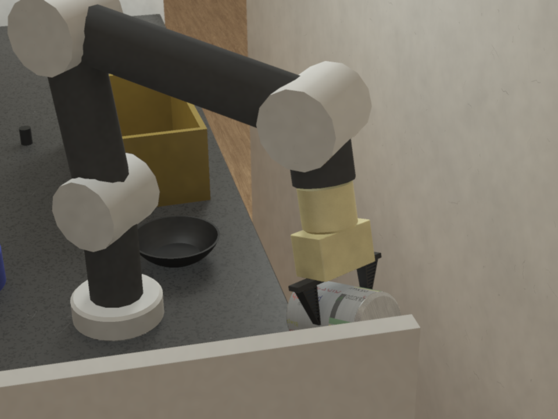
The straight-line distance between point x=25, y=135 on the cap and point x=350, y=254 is 87.9 cm.
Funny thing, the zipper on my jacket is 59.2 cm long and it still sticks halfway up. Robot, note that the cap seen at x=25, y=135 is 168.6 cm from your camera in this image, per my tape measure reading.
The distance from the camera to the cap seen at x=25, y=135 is 168.6 cm.
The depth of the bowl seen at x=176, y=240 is 136.4 cm.
